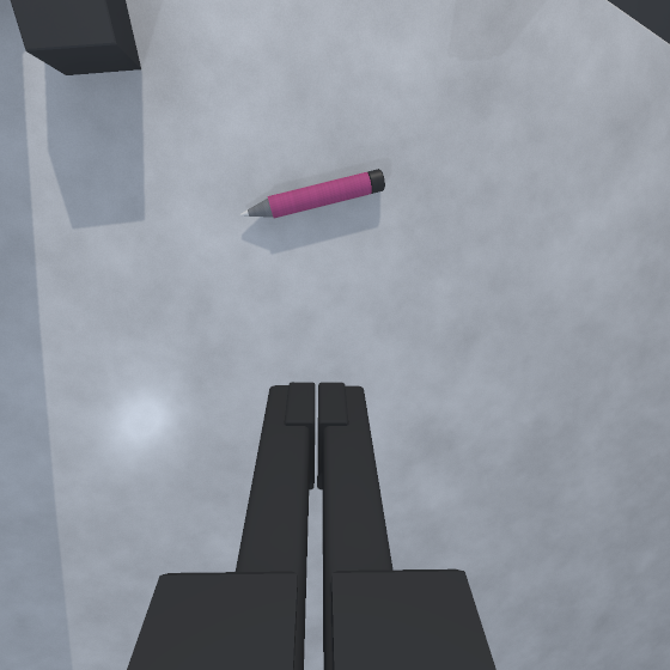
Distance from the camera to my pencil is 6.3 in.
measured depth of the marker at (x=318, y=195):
10.5 in
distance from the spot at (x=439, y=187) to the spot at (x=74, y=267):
10.1 in
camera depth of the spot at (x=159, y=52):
9.5 in
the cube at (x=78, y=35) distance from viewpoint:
7.9 in
